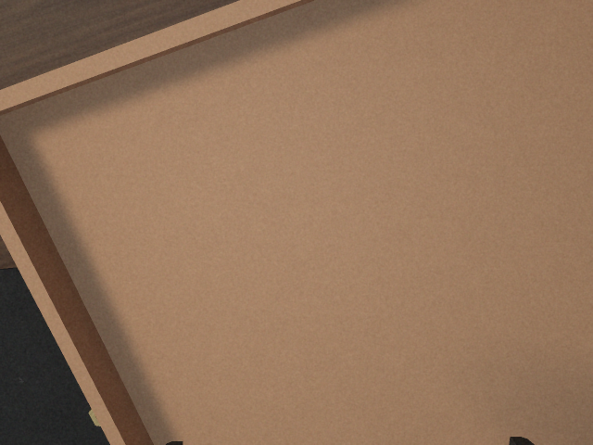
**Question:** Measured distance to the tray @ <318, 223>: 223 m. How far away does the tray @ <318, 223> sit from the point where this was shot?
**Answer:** I think there's been a mix-up: it looks like 223 millimetres, not 223 m.

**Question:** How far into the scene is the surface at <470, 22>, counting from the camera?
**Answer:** 196 millimetres

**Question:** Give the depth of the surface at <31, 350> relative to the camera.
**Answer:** 252 millimetres

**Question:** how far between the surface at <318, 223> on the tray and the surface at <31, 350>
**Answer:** 148 millimetres

